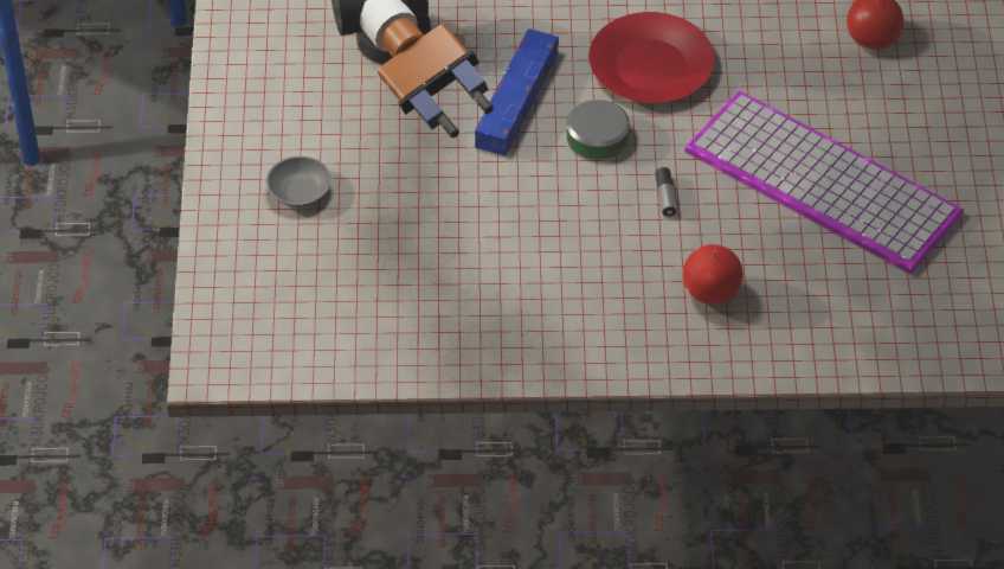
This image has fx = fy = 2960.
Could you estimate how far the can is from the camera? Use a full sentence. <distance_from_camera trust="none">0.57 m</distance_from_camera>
The distance from the camera to the can is 3.97 m.
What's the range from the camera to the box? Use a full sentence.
The distance from the camera to the box is 4.02 m.
